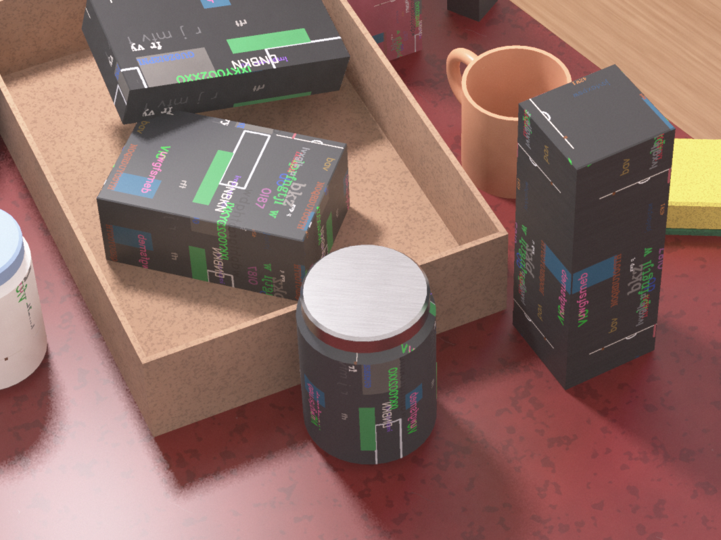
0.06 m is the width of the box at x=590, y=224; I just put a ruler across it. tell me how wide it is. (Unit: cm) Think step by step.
Actual size ≈ 6.0 cm (as stated)
No estimate is needed, so the answer is 6.0 cm.
